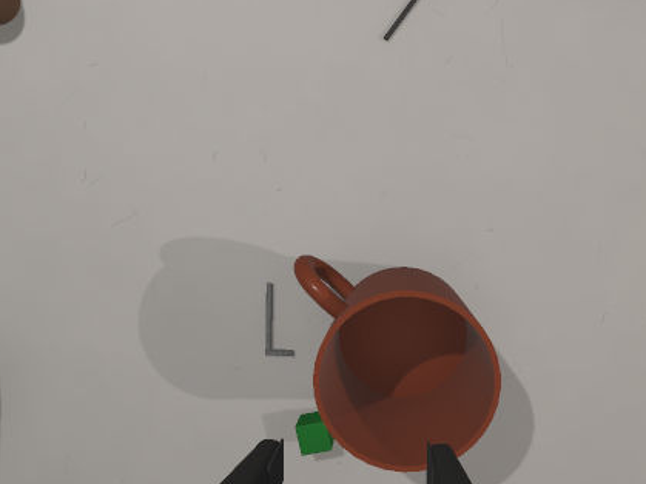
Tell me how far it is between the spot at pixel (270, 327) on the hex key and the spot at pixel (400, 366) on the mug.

A string stretched from the spot at pixel (270, 327) on the hex key to the spot at pixel (400, 366) on the mug would measure 0.09 m.

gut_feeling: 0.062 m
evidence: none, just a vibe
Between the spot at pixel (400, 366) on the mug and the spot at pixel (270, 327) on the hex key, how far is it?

Going straight from the spot at pixel (270, 327) on the hex key to the spot at pixel (400, 366) on the mug covers 0.09 m.

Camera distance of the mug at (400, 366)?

In camera coordinates, the mug at (400, 366) has a depth of 0.301 m.

